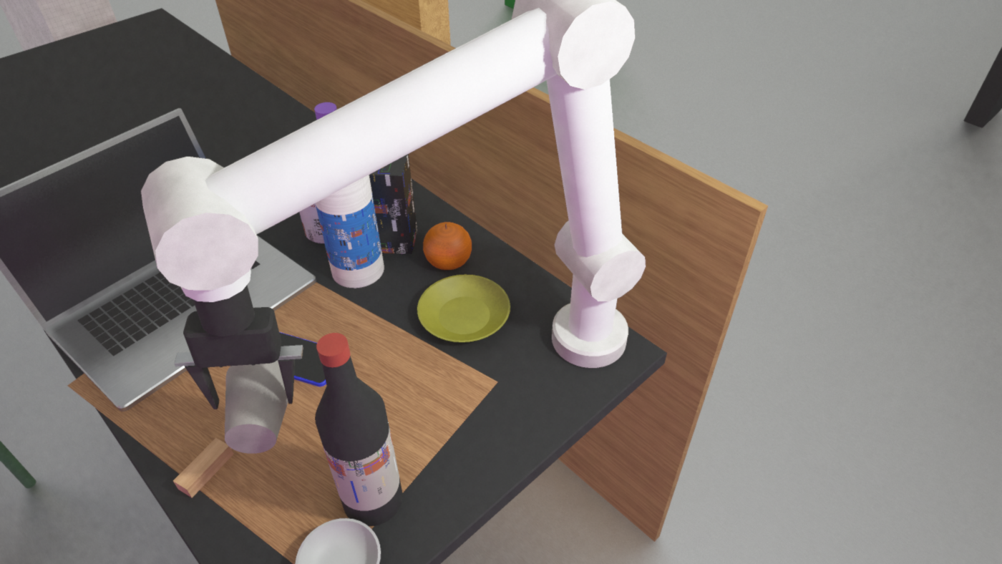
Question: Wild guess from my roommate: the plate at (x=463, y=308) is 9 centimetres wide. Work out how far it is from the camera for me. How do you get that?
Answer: Real size ≈ 14.5 cm
Opposite edges: (417, 308), (509, 308)
Apparent size = 509 - 417 = 92 px
Focal length ≈ 710 px
Distance from the camera = focal length × real size / apparent size = 710 × 14.5 / 92 = 111.9 cm
